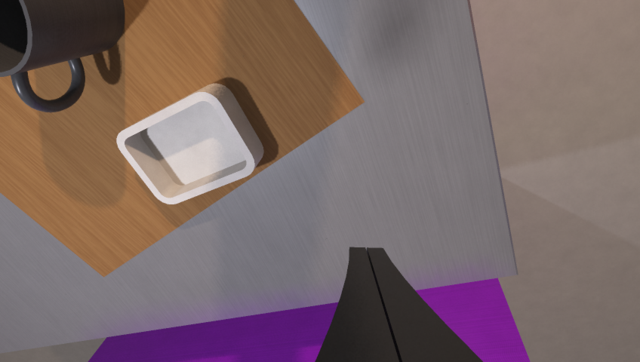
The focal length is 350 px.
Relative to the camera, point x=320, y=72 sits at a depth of 29.5 centimetres.
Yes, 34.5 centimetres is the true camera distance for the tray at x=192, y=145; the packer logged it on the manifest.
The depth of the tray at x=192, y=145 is 34.5 centimetres.
